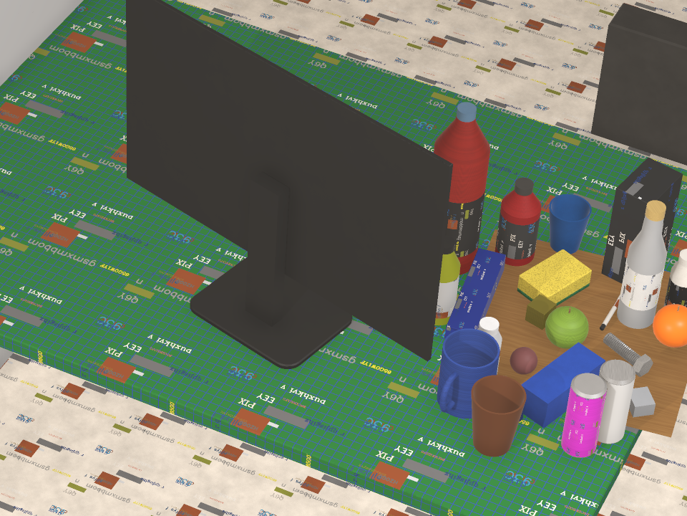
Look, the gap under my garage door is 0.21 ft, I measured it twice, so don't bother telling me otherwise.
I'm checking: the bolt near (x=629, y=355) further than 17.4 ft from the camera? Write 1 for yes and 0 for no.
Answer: 0
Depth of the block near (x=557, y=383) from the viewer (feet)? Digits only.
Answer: 11.9
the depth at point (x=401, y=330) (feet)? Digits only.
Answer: 11.8
